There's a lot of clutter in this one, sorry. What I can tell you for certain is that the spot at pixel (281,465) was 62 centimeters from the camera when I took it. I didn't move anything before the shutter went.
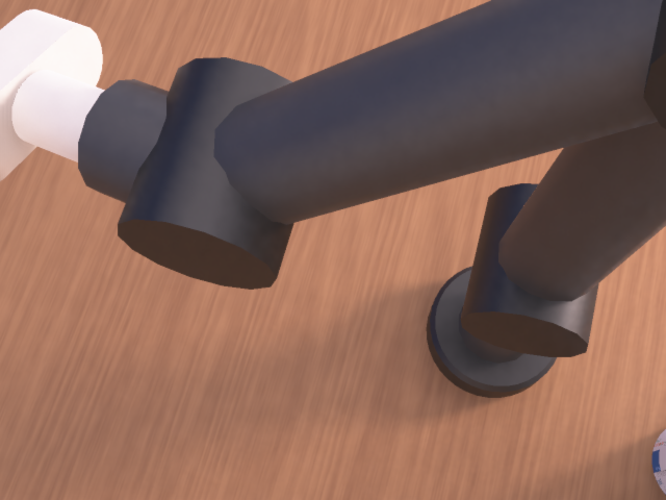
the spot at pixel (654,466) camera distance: 62 centimeters
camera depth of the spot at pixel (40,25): 44 centimeters
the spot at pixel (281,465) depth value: 62 centimeters
